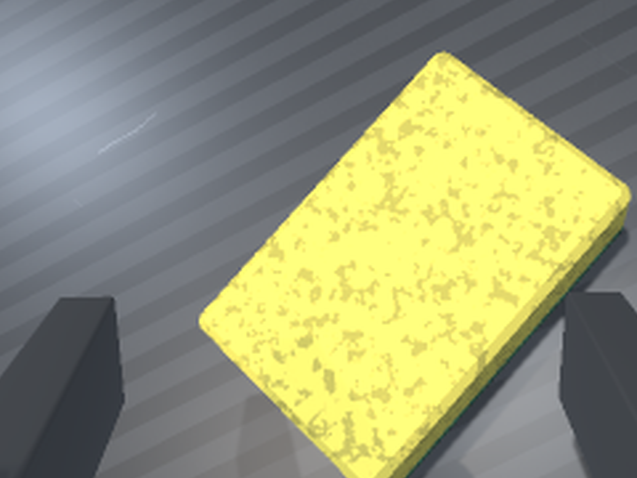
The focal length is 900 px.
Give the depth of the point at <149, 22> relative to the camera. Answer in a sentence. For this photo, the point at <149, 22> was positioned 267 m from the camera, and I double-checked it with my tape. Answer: Roughly 267 mm. The 267 m figure must have the wrong number or unit.
